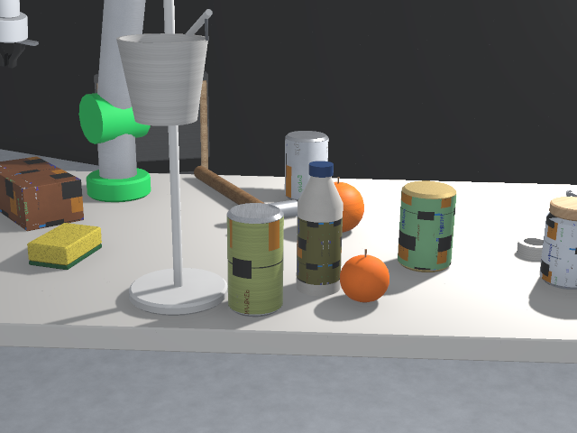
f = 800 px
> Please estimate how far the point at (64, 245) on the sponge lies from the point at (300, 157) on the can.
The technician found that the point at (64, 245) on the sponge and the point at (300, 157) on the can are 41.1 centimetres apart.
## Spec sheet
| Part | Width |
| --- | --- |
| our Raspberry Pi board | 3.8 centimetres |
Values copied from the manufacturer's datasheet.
41.1 centimetres.
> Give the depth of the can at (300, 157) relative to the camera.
Roughly 125.7 centimetres.
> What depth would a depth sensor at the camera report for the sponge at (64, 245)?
Roughly 100 centimetres.
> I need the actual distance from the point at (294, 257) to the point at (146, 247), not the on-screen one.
Roughly 19.9 centimetres.
